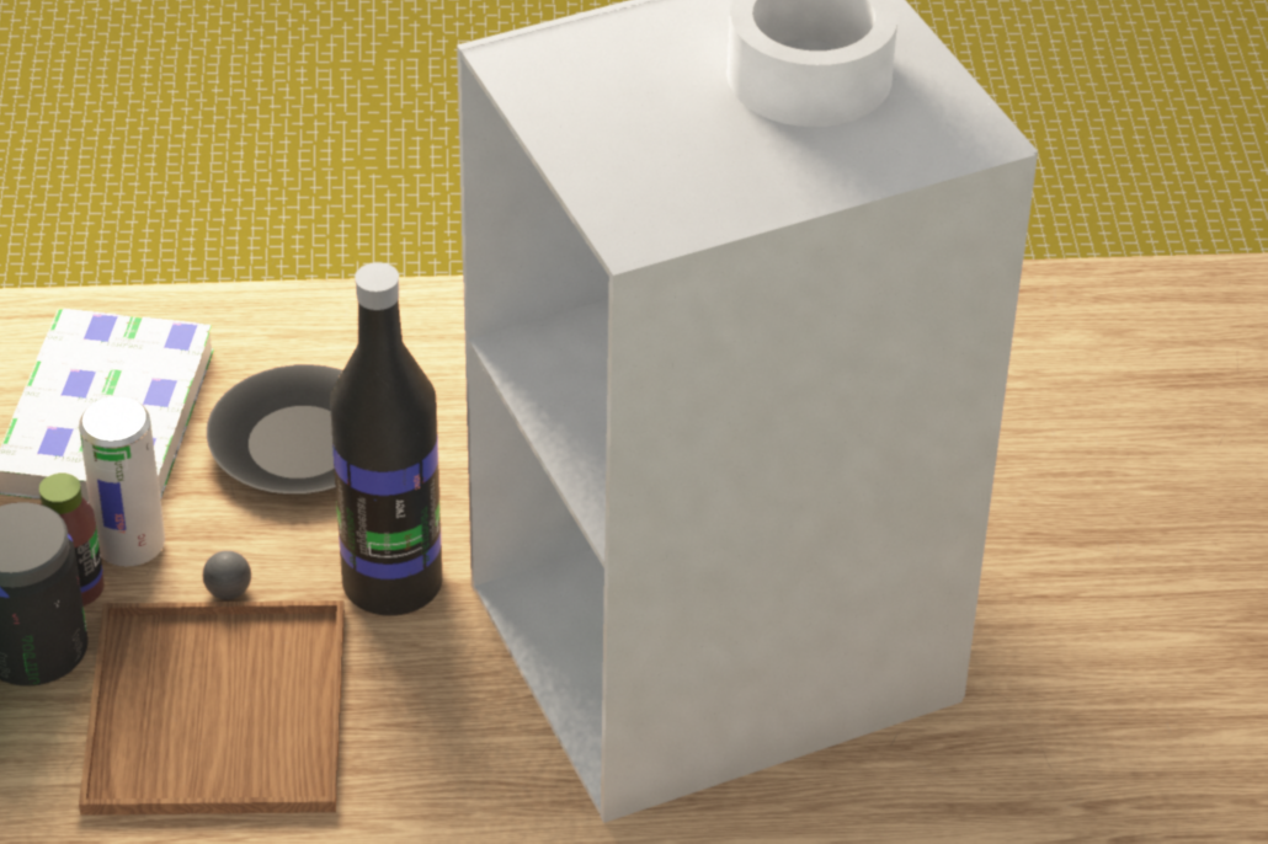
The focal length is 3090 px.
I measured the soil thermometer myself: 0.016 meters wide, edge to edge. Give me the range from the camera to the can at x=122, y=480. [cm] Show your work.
True size ~ 5.0 cm
Endpoints: (88, 486), (156, 477)
Size in pixels = sqrt((156 - 88)**2 + (486 - 477)**2) = 69 px
Depth = focal length * true size / size in pixels = 3090 * 5.0 / 69 = 223.9 cm
